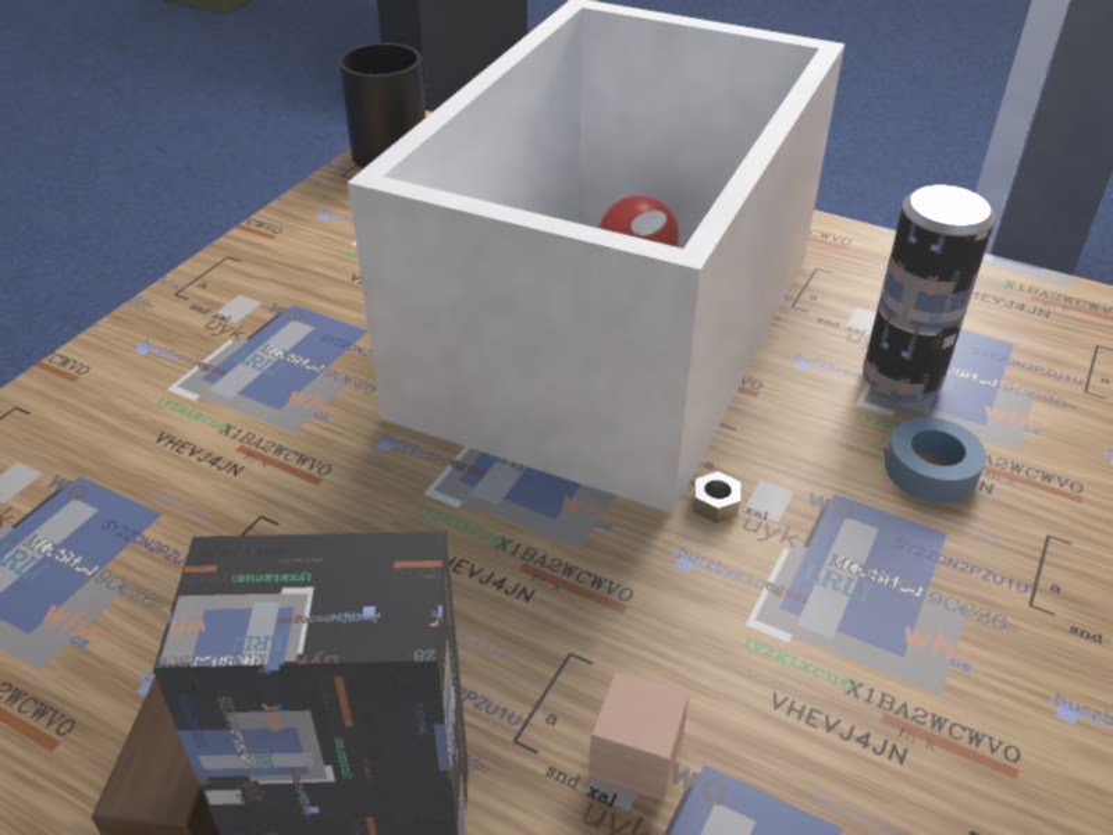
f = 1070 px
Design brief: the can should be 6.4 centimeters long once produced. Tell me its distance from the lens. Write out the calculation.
Real size ≈ 13.9 cm
Edge pixels: (892, 399), (956, 188)
Size in the image = √((956 - 892)² + (399 - 188)²) = 220 px
Depth = focal length · real size / size in the image = 1070 · 13.9 / 220 = 67.6 cm
